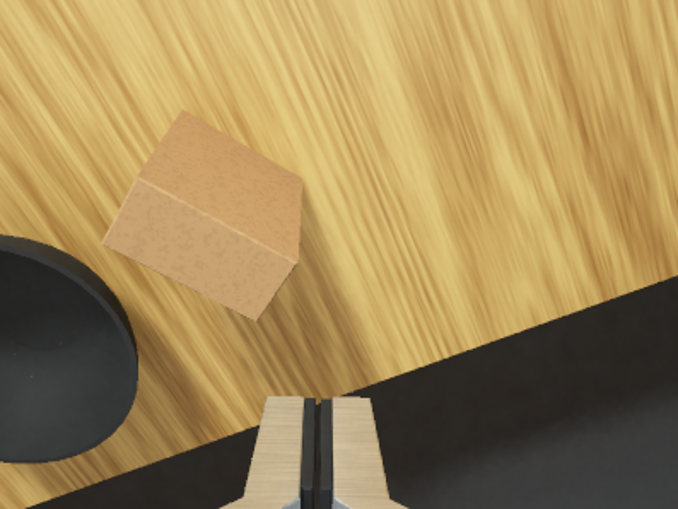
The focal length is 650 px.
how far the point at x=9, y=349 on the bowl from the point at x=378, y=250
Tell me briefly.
Just about 0.213 meters.

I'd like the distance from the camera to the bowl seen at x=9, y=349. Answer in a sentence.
The camera is 0.364 meters from the bowl seen at x=9, y=349.

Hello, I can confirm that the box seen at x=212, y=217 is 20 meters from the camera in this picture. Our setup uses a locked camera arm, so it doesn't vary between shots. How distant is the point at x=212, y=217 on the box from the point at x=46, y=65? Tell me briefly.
Close to 0.129 meters.

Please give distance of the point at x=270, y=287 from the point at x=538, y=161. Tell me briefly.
Just about 0.158 meters.

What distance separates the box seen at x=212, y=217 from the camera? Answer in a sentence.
20 meters can't be right. It looks like about 0.238 meters.

